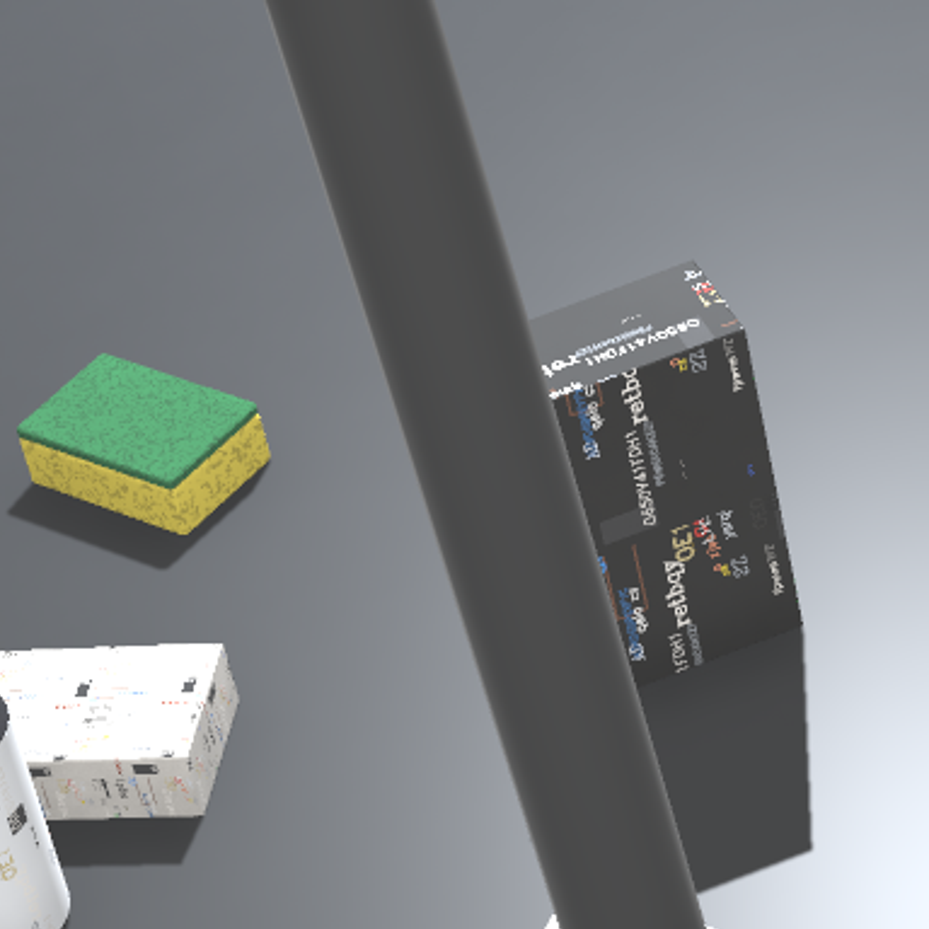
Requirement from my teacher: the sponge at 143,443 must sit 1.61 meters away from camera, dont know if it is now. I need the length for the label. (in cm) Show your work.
Depth ≈ 250.1 cm
Opposite edges: (39, 409), (248, 478)
Apparent span = √((248 - 39)² + (478 - 409)²) = 220 px
Focal length ≈ 4980 px
Real span = depth · apparent span / focal length = 250.1 · 220 / 4980 = 11.0 cm
